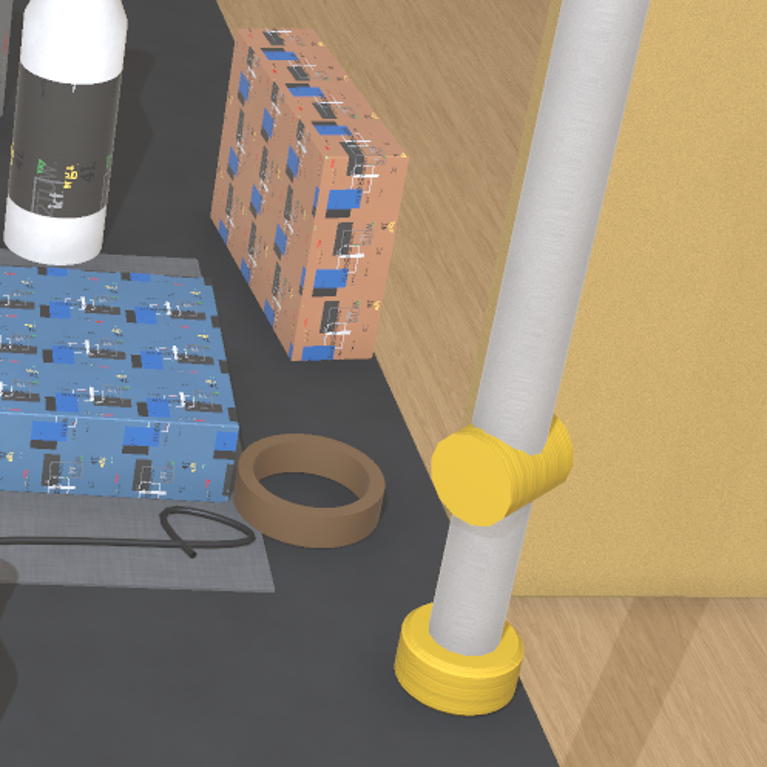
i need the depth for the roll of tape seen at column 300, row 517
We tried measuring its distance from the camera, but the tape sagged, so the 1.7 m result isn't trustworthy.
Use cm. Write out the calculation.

Real size ≈ 9.2 cm
Endpoints: (237, 479), (380, 502)
Size in pixels = √((380 − 237)² + (502 − 479)²) = 145 px
Focal length ≈ 2350 px
Depth = focal length × real size / size in pixels = 2350 × 9.2 / 145 = 149.1 cm
